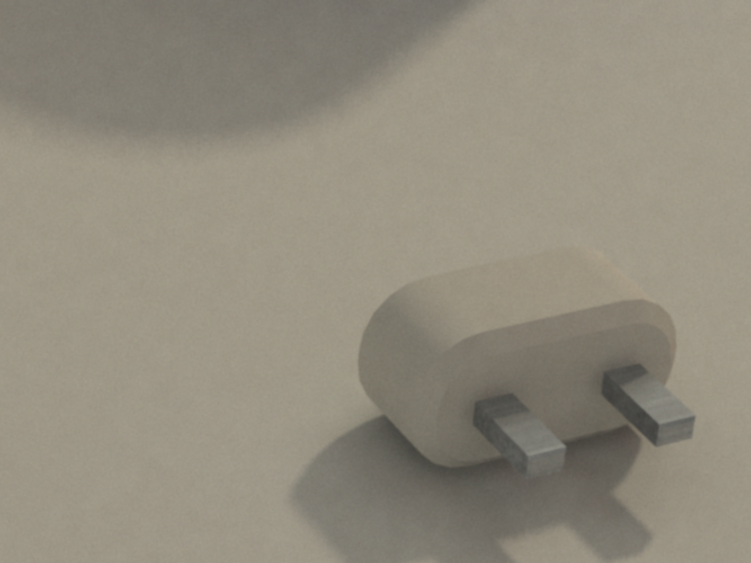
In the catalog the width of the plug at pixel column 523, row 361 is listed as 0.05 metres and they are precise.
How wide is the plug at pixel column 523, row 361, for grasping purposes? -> 0.05 metres
